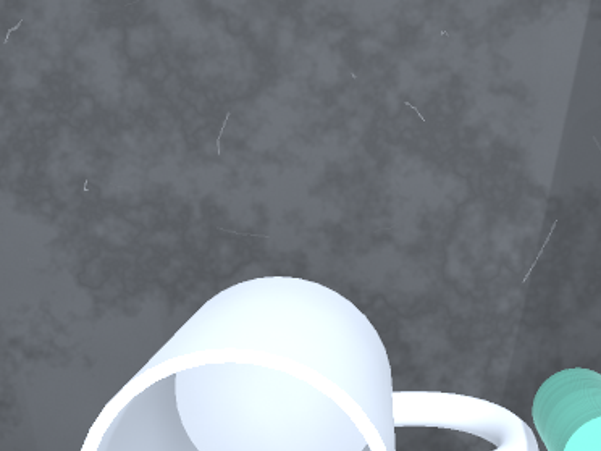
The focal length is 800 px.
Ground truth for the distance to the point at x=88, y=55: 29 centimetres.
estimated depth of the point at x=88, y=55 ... 29 centimetres
